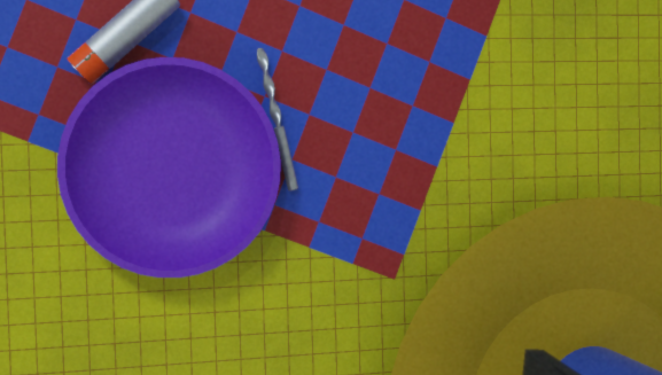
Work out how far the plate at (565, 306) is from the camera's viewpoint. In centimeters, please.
33.6 centimetres

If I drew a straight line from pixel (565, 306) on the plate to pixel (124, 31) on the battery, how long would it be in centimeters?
23.4 centimetres

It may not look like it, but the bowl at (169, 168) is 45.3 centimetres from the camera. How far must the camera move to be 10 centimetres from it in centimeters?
35.3 centimetres

